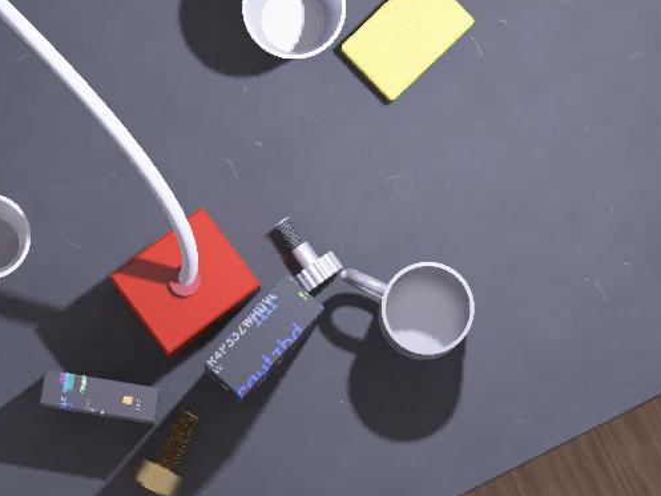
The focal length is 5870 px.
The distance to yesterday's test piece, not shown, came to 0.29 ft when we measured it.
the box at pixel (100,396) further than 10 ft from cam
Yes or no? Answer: yes
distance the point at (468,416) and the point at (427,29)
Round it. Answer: roughly 1 ft
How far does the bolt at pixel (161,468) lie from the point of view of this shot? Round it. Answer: roughly 15 ft
